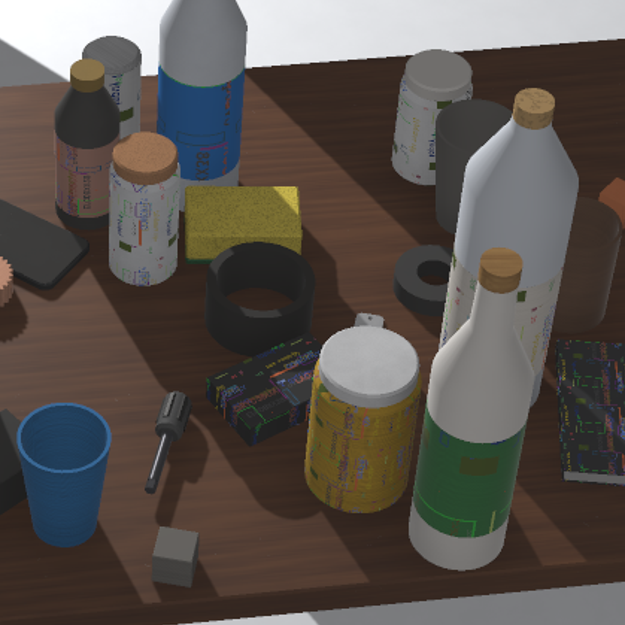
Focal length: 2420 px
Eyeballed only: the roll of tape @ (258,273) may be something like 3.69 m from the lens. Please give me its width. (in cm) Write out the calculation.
Depth: about 204.9 cm
Opposite edges: (206, 299), (312, 299)
Apparent size = 312 - 206 = 106 px
Actual size = depth * apparent size / focal length = 204.9 * 106 / 2420 = 9.0 cm
